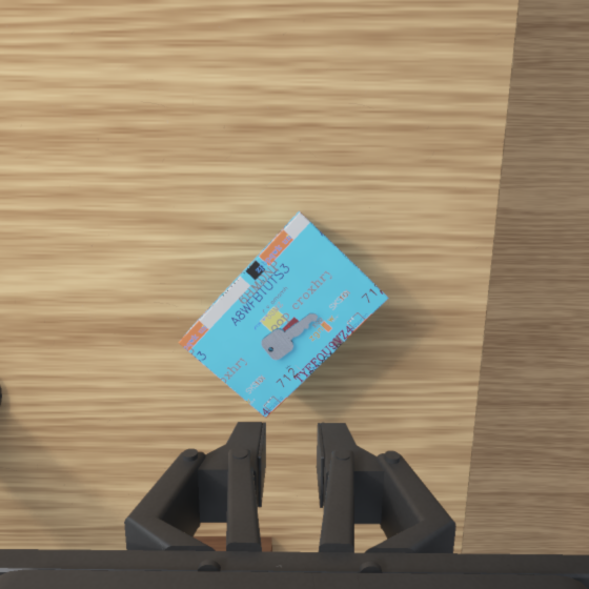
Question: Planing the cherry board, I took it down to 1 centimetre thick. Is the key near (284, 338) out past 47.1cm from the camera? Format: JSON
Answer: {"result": false}

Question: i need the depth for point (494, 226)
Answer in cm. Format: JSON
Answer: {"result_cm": 37.3}

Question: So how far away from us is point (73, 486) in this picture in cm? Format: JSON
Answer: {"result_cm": 43}

